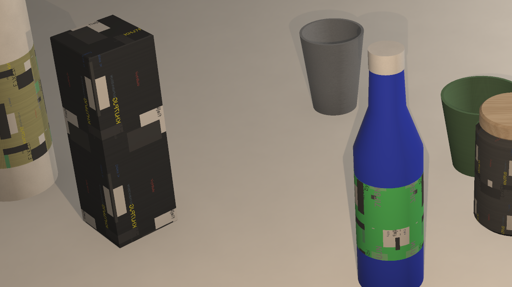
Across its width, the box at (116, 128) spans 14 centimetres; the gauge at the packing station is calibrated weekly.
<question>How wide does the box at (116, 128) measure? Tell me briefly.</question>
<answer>The box at (116, 128) measures 14 centimetres across.</answer>
